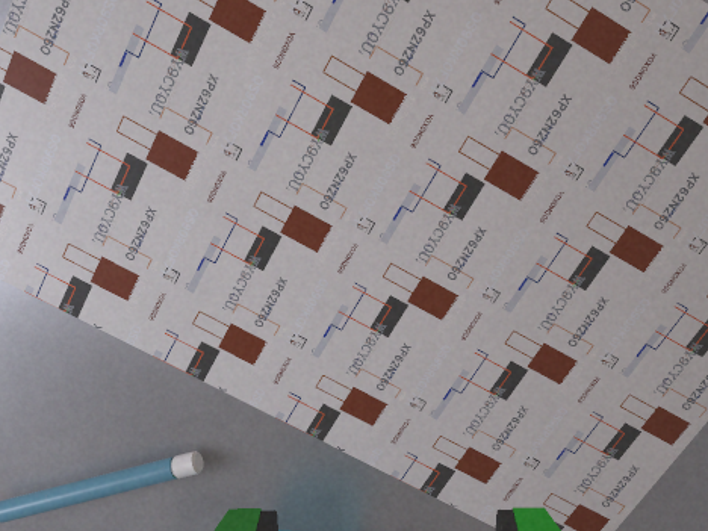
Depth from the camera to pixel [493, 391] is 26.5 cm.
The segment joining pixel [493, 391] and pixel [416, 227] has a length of 7.4 cm.
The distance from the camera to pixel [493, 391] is 26.5 cm.
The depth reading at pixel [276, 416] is 27.6 cm.
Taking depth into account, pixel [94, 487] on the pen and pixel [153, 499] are 2.5 cm apart.
